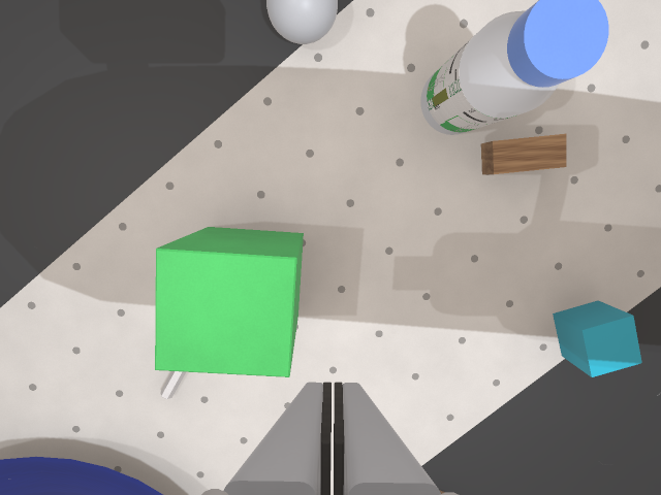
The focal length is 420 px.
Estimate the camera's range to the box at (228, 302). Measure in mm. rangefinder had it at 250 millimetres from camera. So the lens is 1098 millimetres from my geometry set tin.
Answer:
250 millimetres
